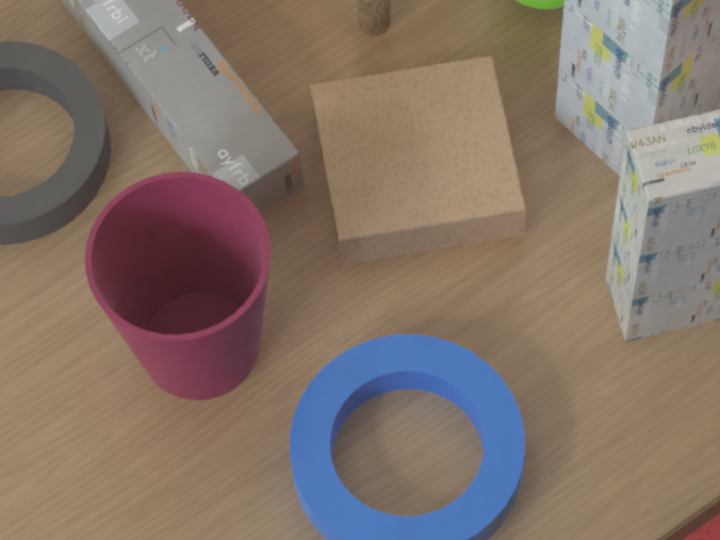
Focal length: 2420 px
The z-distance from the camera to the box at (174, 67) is 126 cm.
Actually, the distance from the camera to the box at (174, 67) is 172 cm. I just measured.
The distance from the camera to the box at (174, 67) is 172 cm.
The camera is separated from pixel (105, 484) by 165 cm.
